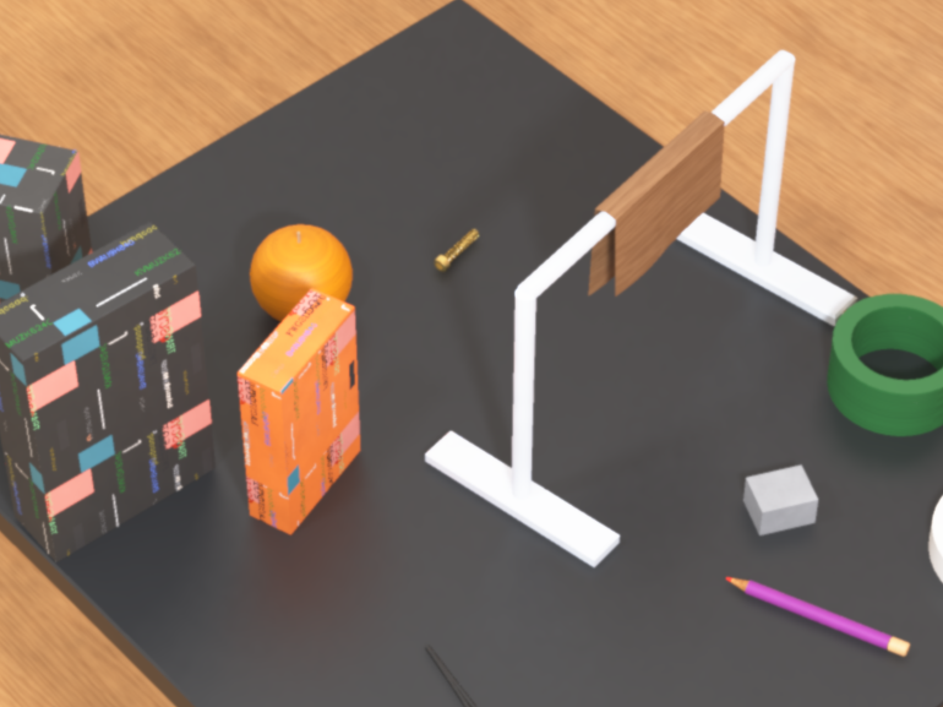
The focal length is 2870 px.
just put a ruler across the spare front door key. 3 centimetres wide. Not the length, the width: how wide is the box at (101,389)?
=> The width across the box at (101,389) works out to 16 centimetres.
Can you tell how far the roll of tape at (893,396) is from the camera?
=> The distance from the camera to the roll of tape at (893,396) is 214 centimetres.
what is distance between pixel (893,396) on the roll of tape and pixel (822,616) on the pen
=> Between pixel (893,396) on the roll of tape and pixel (822,616) on the pen, the distance is 19 centimetres.
